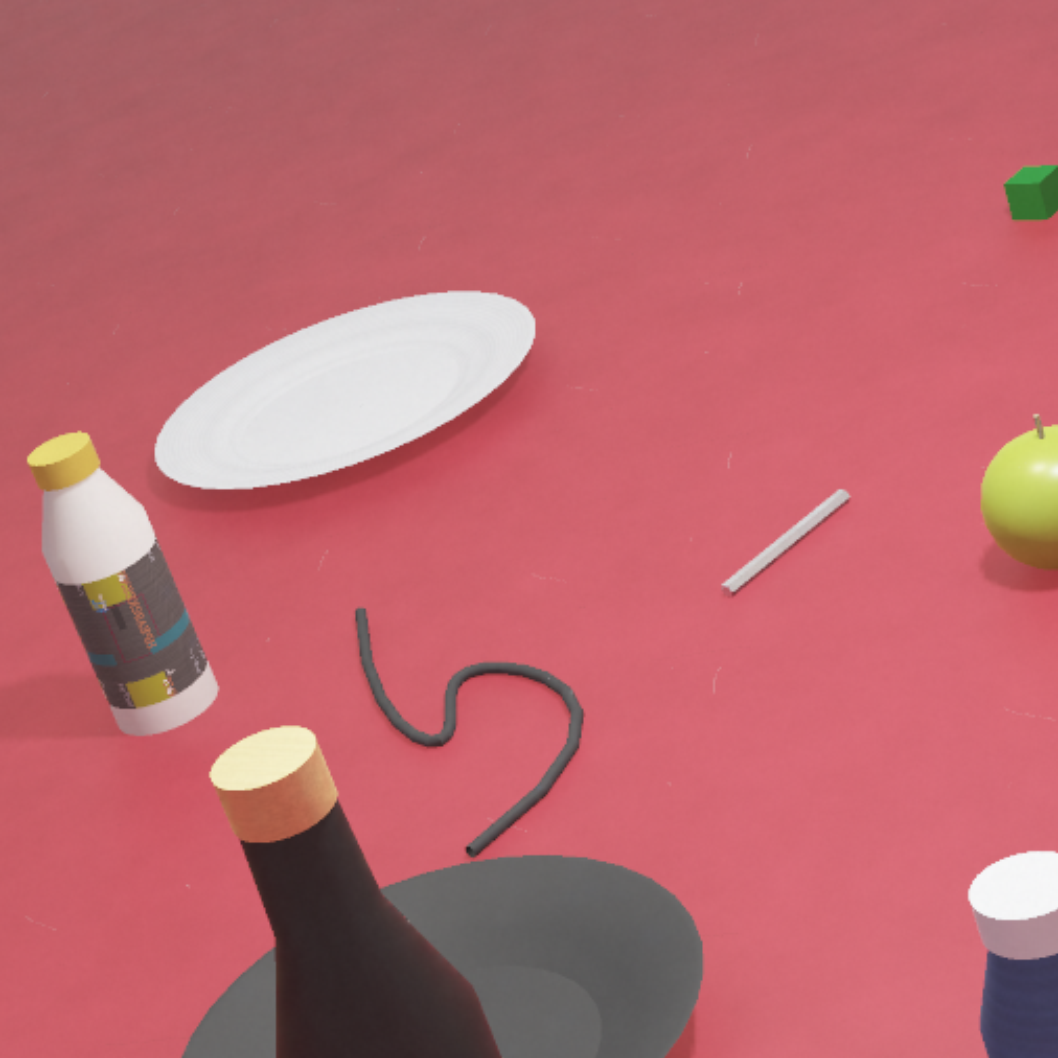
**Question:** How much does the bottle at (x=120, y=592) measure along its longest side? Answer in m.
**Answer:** 0.15 m

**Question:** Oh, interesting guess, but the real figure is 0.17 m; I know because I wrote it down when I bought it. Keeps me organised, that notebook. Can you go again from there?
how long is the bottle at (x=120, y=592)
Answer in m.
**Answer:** 0.17 m

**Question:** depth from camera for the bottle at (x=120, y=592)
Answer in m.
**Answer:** 1.52 m

